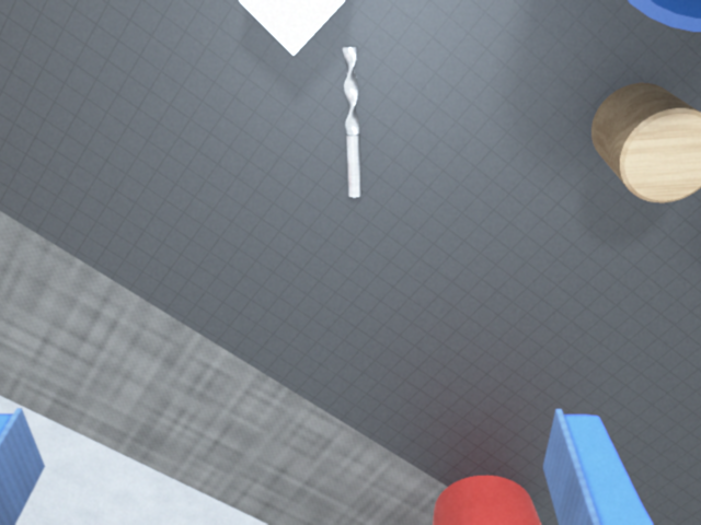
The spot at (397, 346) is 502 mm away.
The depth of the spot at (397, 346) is 502 mm.
